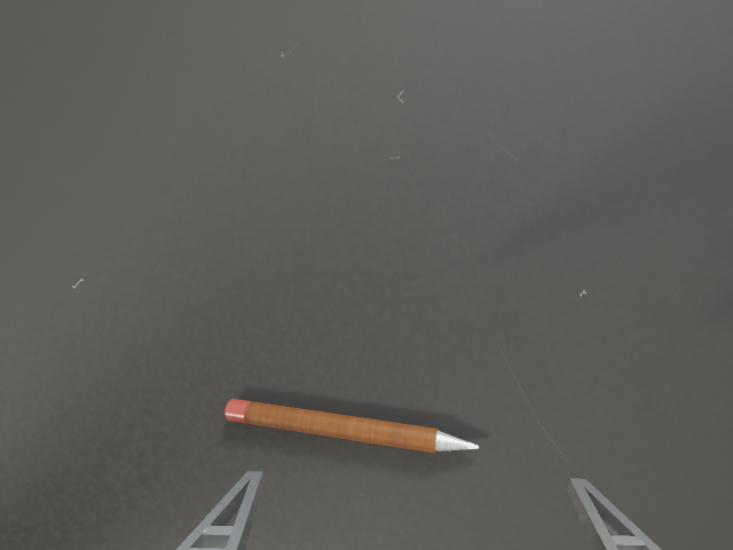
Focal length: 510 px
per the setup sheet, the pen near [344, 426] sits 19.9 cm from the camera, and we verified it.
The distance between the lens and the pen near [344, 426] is 19.9 cm.
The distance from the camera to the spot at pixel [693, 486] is 17.7 cm.
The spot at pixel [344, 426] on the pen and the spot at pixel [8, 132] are 22.8 cm apart.
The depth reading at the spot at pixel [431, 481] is 19.8 cm.
